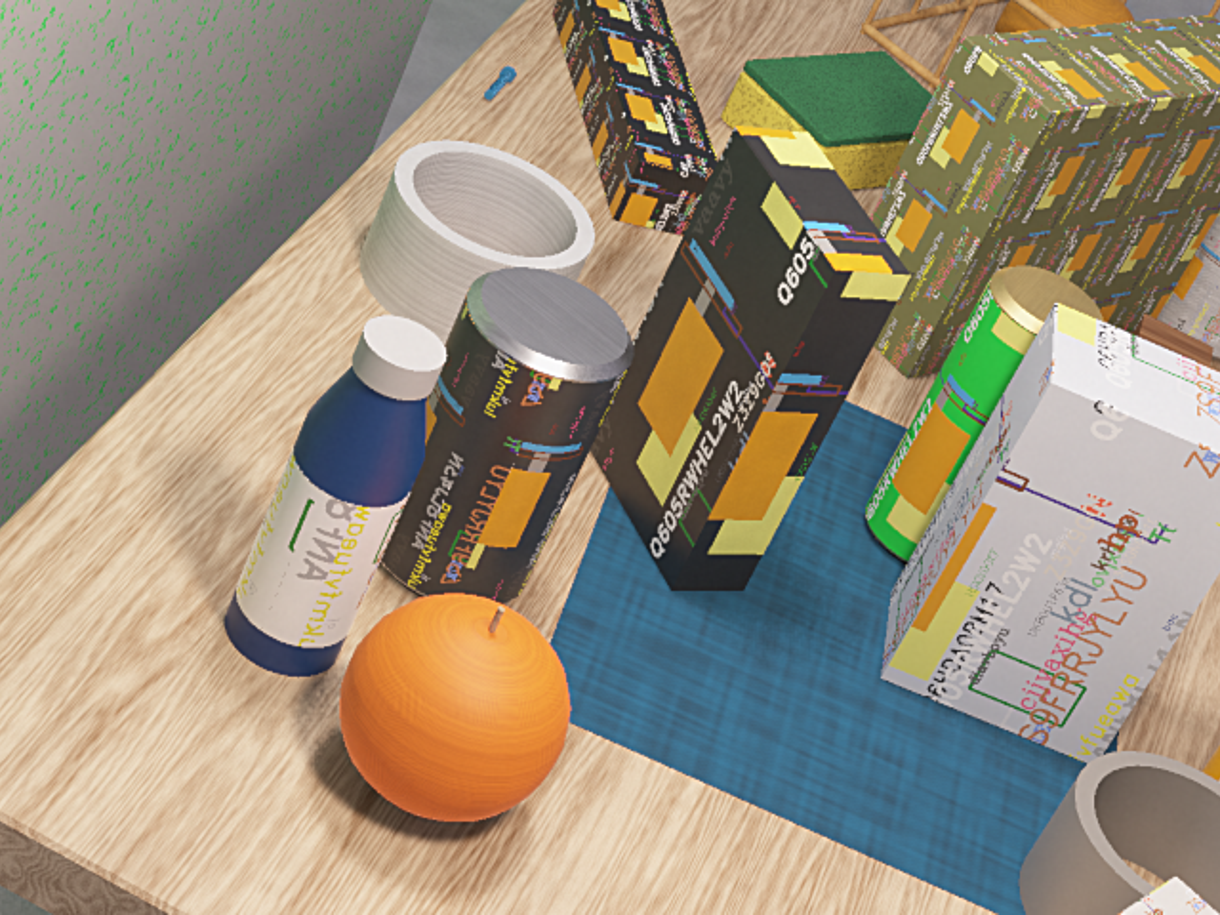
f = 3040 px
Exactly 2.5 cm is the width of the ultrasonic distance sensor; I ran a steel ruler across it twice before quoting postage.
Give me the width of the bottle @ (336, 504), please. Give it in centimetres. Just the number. 4
